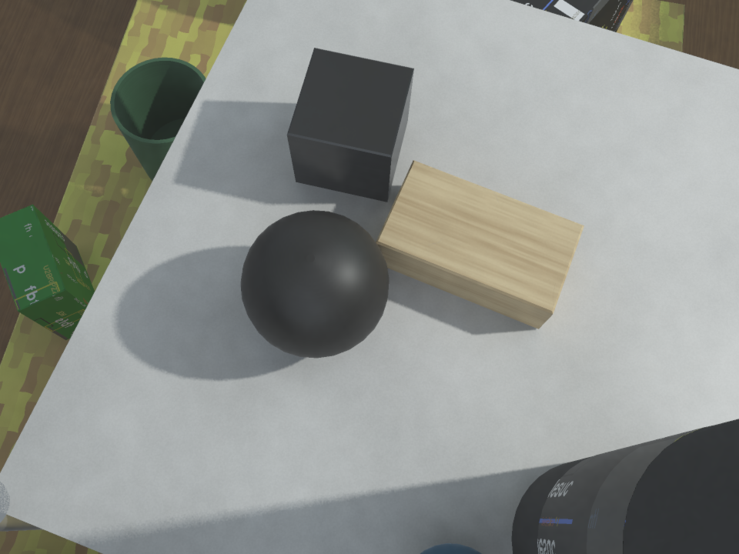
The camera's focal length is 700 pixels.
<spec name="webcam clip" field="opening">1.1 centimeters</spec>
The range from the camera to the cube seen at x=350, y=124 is 26.7 centimeters.
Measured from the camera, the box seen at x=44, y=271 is 48.6 centimeters away.
